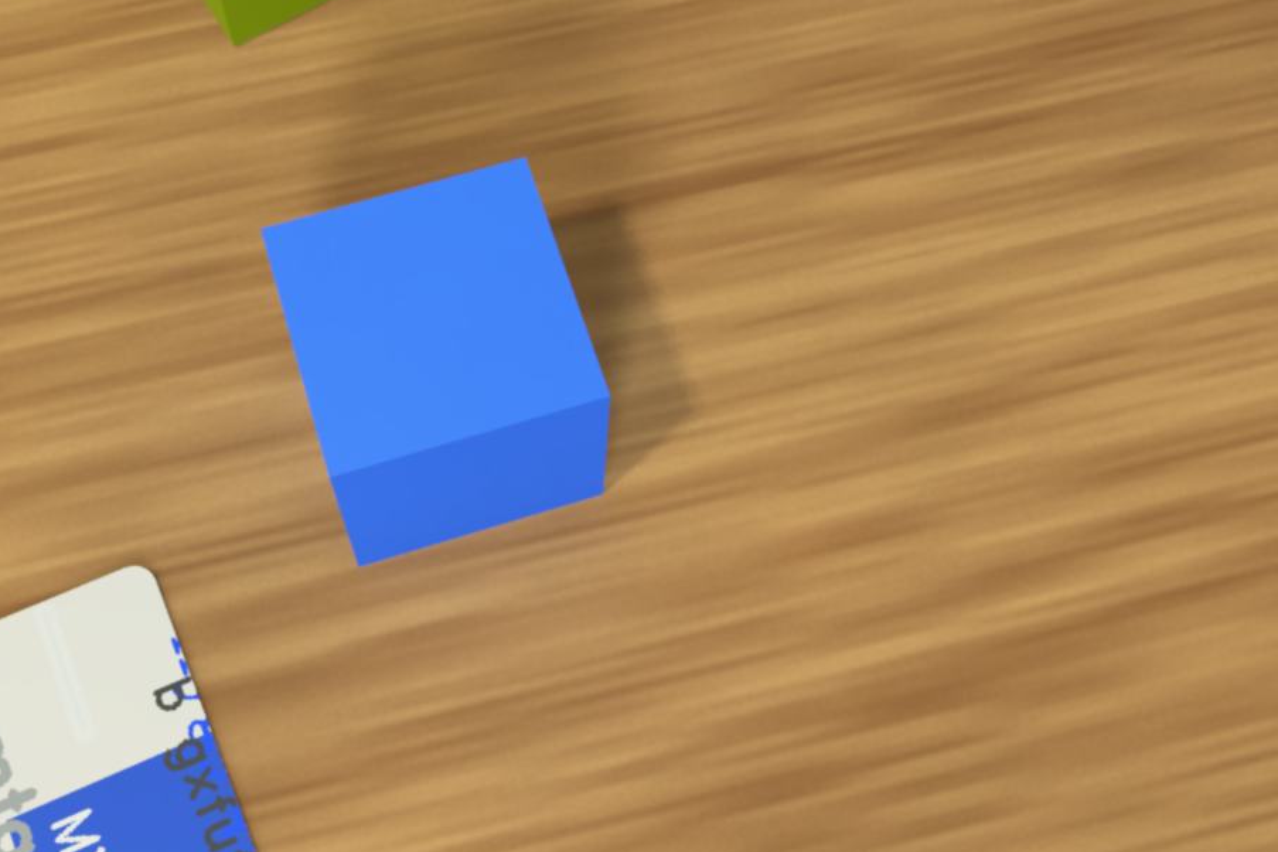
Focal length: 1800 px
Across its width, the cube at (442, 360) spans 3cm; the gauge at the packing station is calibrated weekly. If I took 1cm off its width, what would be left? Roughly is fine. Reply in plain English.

That would be 2cm.

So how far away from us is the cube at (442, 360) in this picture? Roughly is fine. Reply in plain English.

Measured from the camera, the cube at (442, 360) is 19cm away.

